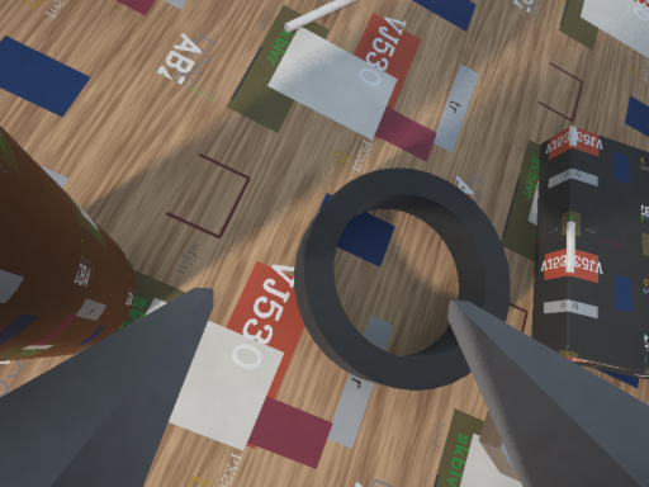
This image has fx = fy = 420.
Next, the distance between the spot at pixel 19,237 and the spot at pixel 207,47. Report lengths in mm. My estimate is 177 millimetres.
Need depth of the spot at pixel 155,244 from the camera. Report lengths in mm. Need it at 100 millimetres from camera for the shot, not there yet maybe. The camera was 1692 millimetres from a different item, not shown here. Around 191 millimetres.
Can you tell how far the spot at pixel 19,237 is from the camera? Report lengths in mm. Approximately 74 millimetres.
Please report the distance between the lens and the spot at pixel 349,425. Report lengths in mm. The spot at pixel 349,425 sits about 194 millimetres away.
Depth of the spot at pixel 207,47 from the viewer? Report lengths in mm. 219 millimetres, roughly.
